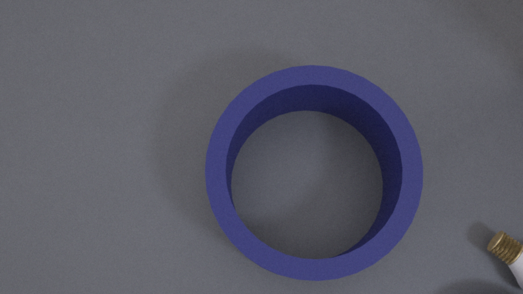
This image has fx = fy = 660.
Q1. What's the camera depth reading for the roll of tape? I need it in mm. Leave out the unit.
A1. 311

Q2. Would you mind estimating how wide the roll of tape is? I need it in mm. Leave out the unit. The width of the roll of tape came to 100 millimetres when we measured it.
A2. 100

